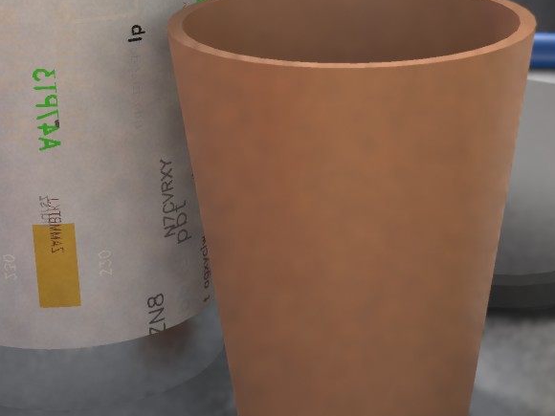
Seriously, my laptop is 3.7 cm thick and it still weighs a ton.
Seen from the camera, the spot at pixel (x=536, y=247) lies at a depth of 35.7 cm.
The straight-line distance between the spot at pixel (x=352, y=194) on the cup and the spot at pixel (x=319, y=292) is 2.2 cm.
